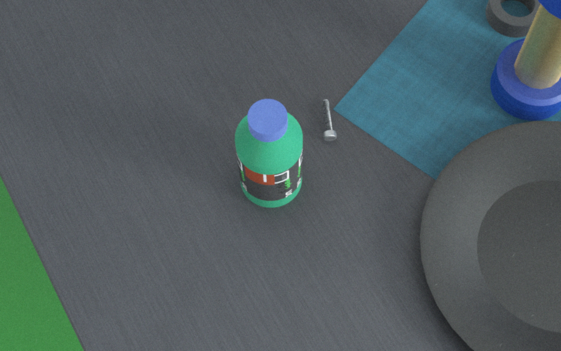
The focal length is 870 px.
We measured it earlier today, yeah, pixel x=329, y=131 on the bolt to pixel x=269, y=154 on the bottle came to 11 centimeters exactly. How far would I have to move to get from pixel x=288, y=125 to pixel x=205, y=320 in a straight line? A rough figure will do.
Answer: 17 centimeters
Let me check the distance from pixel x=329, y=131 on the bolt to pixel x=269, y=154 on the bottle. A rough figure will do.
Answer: Straight line: 11 centimeters.
